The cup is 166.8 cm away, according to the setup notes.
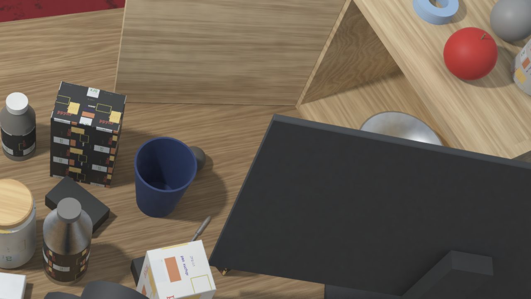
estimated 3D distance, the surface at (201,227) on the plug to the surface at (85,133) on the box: 32 cm.
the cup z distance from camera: 166.8 cm.
